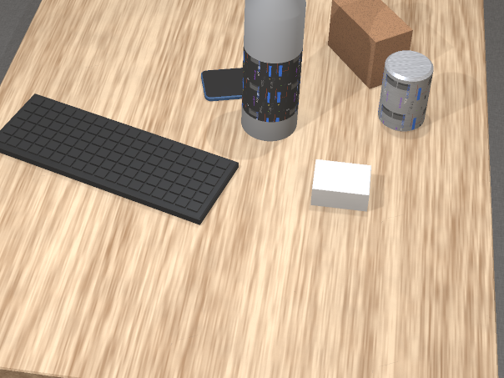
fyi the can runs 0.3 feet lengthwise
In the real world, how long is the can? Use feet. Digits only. 0.3
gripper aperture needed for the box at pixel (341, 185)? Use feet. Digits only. 0.2
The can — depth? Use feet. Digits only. 3.9
